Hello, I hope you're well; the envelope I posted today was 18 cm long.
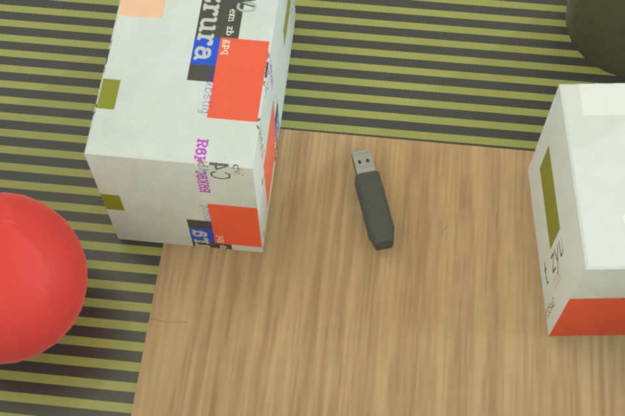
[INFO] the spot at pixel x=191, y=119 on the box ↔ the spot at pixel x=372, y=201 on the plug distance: 9.3 cm
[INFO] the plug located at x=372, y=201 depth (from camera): 43.9 cm
